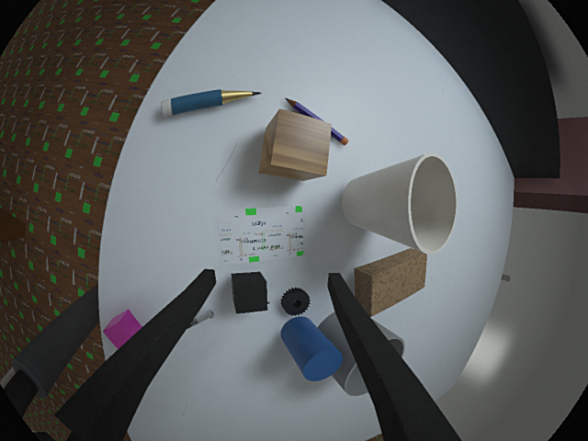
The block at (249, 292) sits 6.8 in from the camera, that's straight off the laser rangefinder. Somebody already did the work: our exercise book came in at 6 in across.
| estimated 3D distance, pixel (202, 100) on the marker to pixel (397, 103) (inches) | 10.7 |
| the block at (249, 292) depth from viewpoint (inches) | 6.8 |
